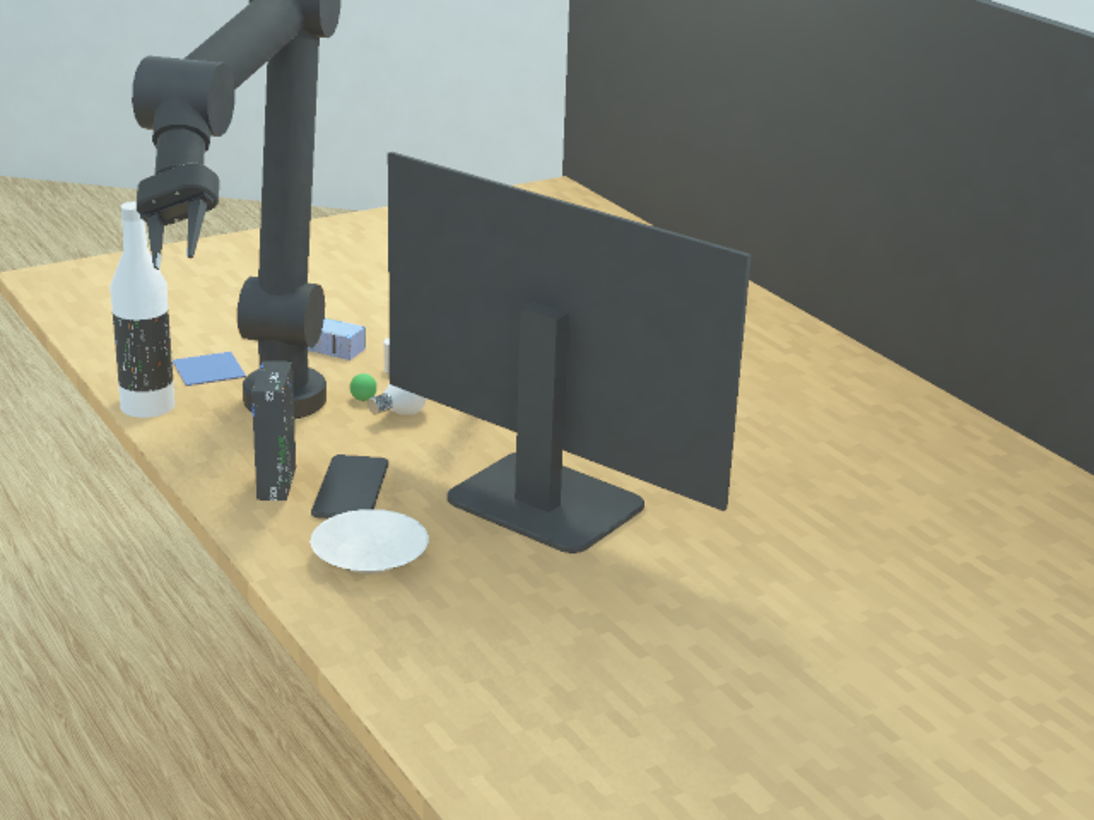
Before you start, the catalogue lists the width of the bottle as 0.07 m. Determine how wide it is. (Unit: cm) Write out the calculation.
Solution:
True span ≈ 7.0 cm (from the question)
Answer: 7.0 cm
